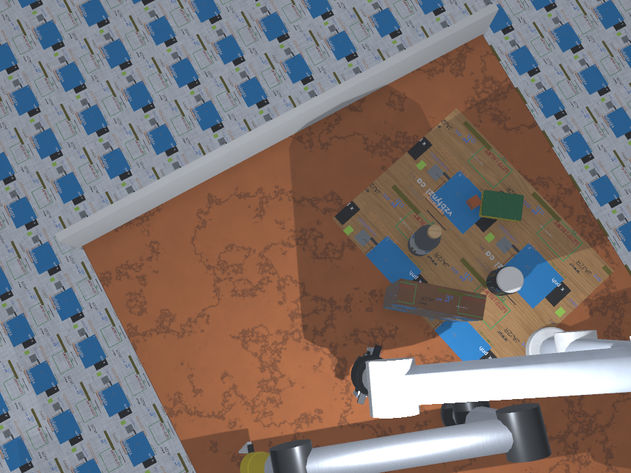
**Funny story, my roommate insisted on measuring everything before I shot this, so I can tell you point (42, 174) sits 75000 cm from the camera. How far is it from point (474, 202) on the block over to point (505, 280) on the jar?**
22.5 cm

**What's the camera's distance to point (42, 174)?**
About 252.7 cm, going by the photo. Is 75000 cm a typo?

